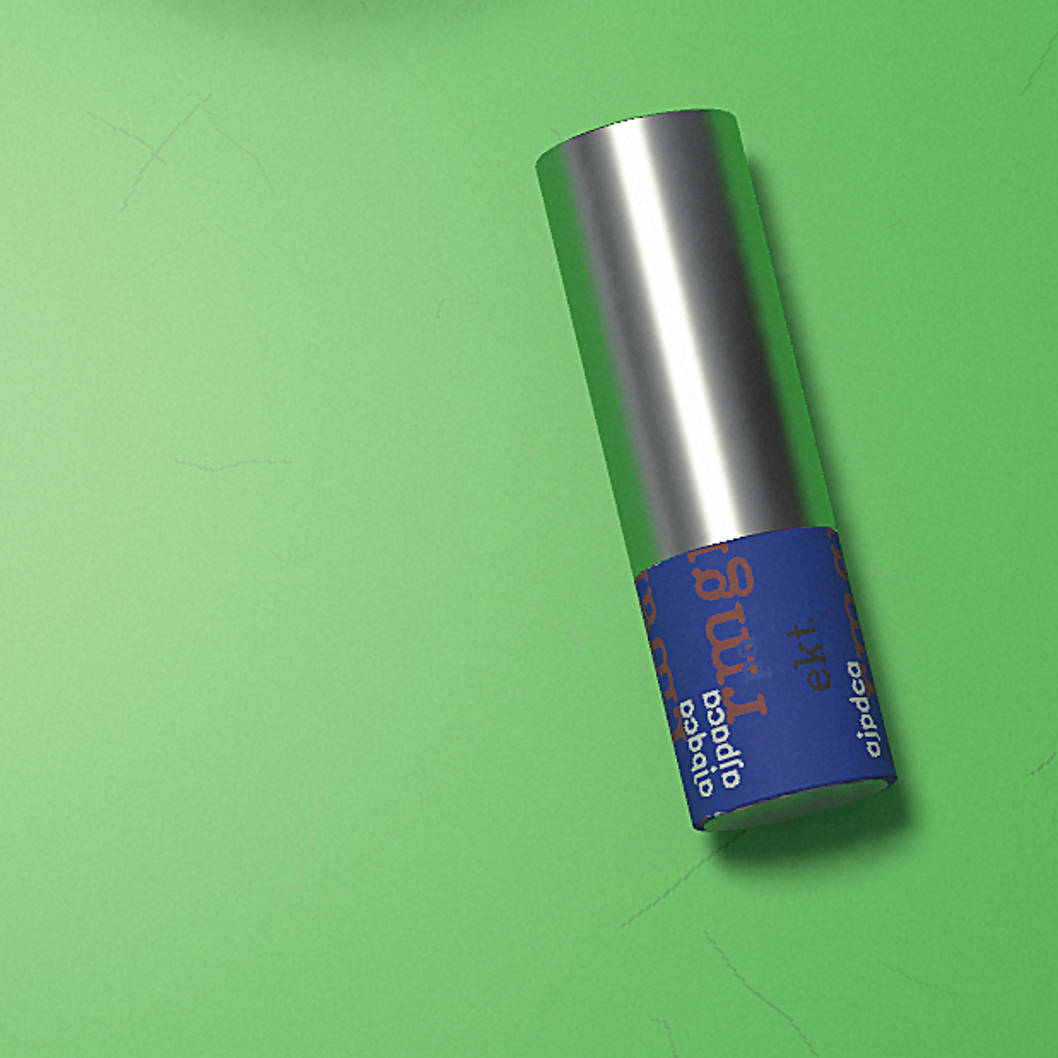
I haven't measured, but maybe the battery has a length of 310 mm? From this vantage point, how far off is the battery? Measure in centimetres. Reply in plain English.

The camera sees the battery at a depth of 62.1 centimeters.

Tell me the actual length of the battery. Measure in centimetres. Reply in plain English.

The overall length of the battery works out to 7.2 centimeters.

